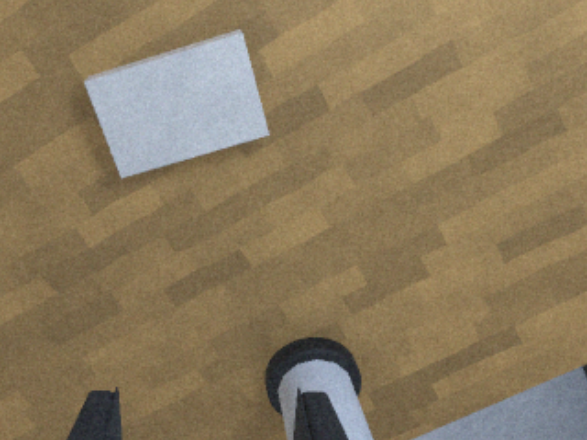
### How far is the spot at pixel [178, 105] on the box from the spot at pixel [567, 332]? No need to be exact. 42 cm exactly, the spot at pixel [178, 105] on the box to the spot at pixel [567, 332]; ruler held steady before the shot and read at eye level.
42 cm

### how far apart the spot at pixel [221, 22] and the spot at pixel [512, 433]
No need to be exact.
161 cm

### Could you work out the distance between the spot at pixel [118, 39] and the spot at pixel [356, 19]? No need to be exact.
17 cm

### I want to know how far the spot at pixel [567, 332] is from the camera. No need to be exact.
57 cm

